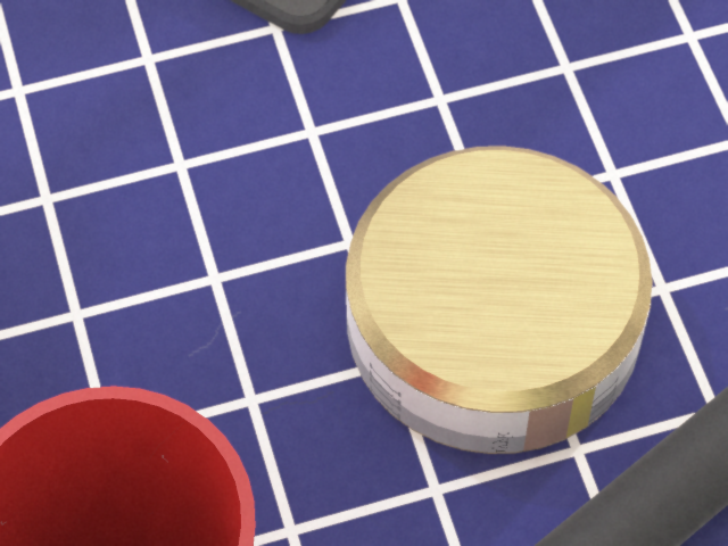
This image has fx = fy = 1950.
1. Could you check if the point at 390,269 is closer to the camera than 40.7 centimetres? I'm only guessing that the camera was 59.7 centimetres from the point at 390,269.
Nope.
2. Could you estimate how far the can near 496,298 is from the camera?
Roughly 53.3 centimetres.
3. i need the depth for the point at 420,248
Roughly 54.1 centimetres.
